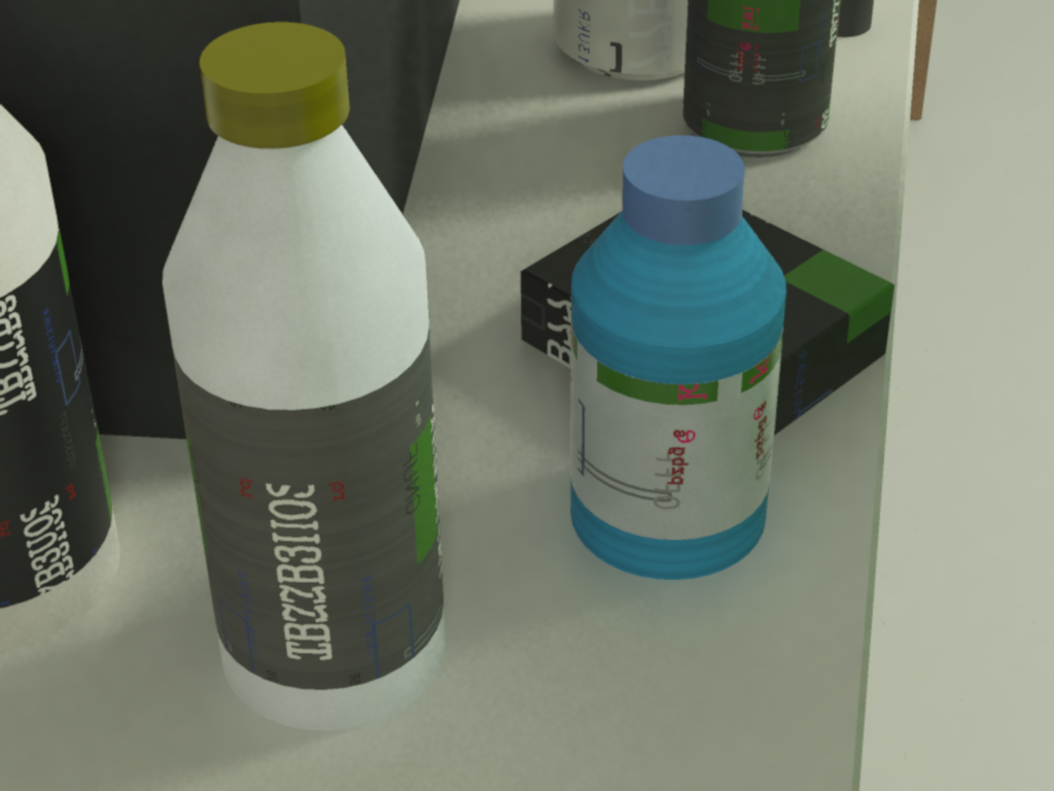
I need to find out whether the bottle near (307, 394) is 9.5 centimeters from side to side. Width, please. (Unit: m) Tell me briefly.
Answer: Just about 0.057 m.
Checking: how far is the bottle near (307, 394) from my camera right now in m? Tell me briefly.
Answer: It's 0.423 m away.
